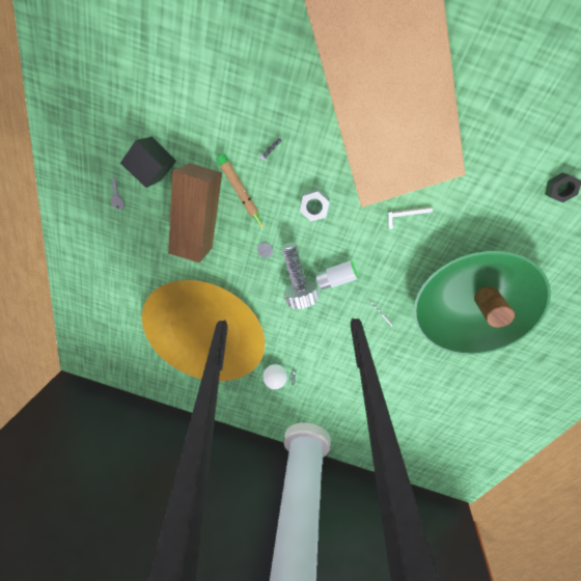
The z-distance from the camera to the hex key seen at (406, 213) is 0.392 m.
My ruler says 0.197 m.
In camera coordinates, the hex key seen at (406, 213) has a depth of 0.197 m.
